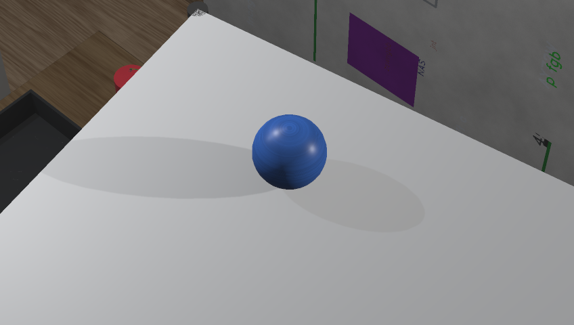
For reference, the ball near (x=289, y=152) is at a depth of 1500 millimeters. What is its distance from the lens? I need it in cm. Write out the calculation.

Depth = 150.0 cm (given)
There's nothing to calculate: the depth is 150.0 cm.
